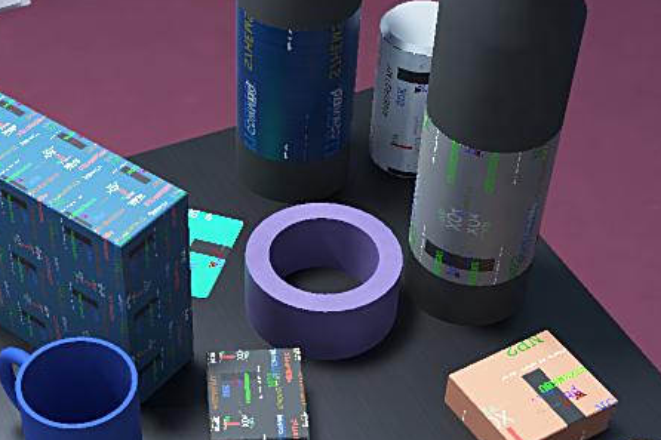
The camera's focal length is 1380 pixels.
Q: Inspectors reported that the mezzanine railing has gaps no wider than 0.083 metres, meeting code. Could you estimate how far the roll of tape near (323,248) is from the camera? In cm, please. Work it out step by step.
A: Real size ≈ 10.3 cm
Endpoints: (246, 278), (399, 284)
Size in the image = √((399 − 246)² + (284 − 278)²) = 153 px
Depth = focal length × real size / size in the image = 1380 × 10.3 / 153 = 92.9 cm
